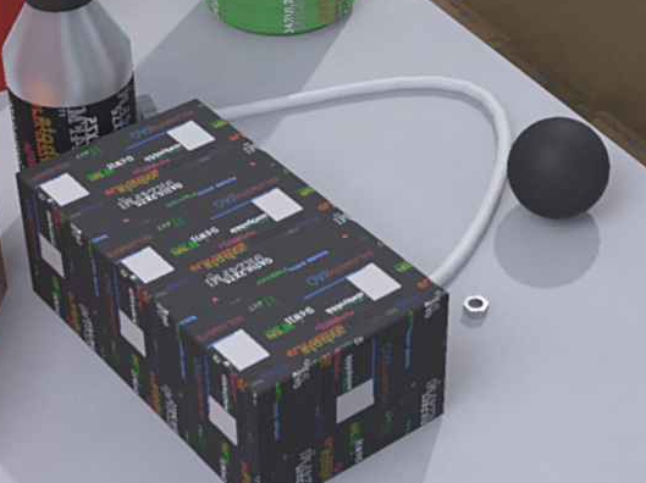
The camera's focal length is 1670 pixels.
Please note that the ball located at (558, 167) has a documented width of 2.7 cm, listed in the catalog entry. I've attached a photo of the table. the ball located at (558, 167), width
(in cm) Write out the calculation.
Physical size = 2.7 cm (your figure)
There's nothing to calculate: the width is 2.7 cm.
